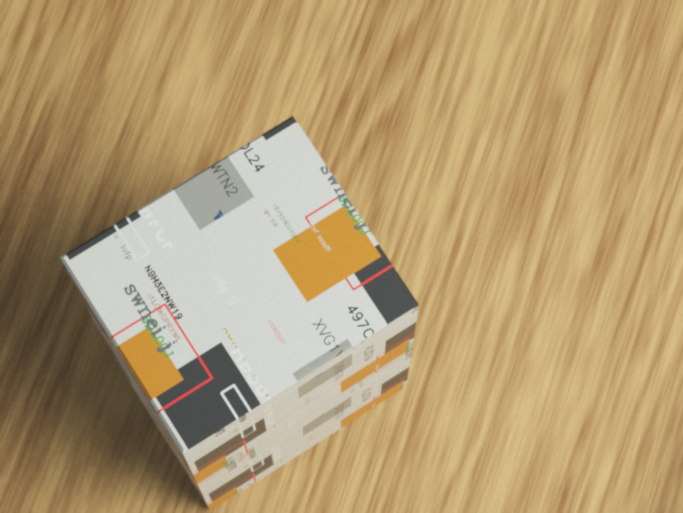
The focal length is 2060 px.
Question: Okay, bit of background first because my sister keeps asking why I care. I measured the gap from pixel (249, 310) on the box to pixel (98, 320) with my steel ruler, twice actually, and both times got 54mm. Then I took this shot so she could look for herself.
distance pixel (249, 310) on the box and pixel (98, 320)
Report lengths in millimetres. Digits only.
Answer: 54

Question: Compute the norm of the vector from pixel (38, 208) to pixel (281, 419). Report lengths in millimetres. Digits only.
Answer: 170

